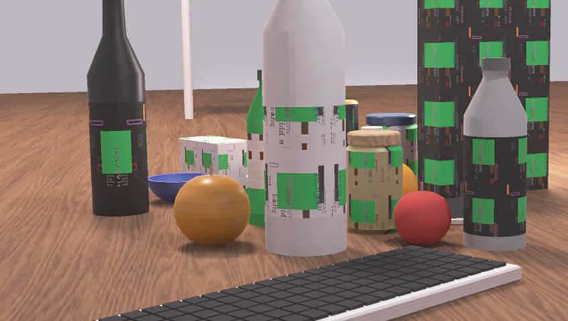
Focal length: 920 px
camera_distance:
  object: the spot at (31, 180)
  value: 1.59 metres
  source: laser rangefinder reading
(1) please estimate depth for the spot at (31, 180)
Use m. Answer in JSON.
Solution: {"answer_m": 1.59}
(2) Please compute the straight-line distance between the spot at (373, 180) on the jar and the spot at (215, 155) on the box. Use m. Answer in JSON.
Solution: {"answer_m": 0.38}
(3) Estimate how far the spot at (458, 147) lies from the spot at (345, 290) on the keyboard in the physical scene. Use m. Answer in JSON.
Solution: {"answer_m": 0.6}
